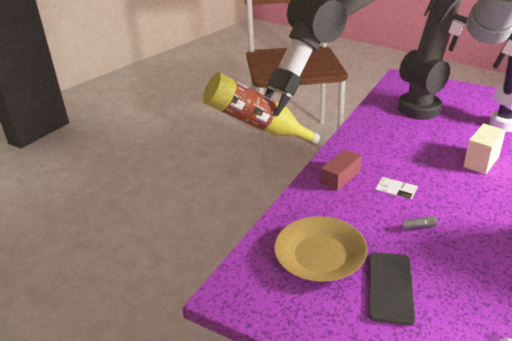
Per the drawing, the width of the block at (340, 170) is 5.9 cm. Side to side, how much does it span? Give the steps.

True size = 5.9 cm, as given
No estimate is needed, so the answer is 5.9 cm.
